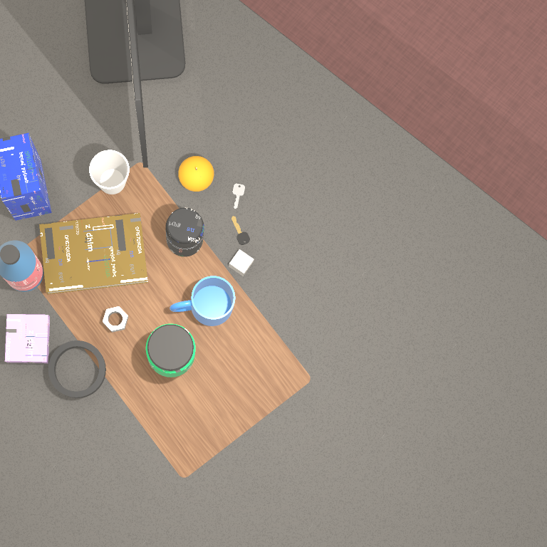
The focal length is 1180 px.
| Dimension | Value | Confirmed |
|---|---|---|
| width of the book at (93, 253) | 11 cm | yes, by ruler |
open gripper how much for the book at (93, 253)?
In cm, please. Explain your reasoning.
True span = 11.0 cm (as stated)
So the width is 11.0 cm.
